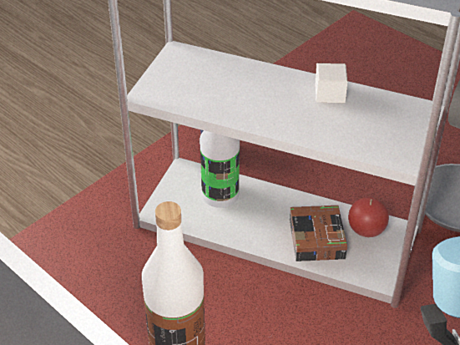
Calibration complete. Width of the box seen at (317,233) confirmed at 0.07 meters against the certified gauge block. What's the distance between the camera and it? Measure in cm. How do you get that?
Physical size = 7.0 cm (as stated)
Endpoints: (291, 234), (343, 231)
Size in the image = sqrt((343 - 291)^2 + (234 - 231)^2) = 52 px
Focal length ≈ 850 px
Depth = focal length * physical size / size in the image = 850 * 7.0 / 52 = 114.4 cm
